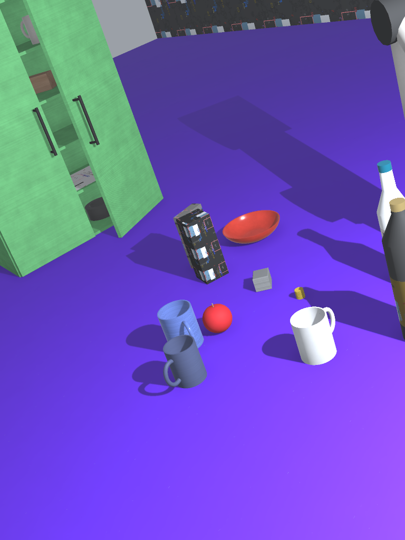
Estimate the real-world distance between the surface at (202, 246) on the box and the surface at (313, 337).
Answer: About 0.56m.
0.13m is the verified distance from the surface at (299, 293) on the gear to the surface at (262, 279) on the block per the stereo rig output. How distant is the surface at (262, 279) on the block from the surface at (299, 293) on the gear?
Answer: 0.13m.
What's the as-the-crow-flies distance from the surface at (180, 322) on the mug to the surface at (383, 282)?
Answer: About 0.51m.
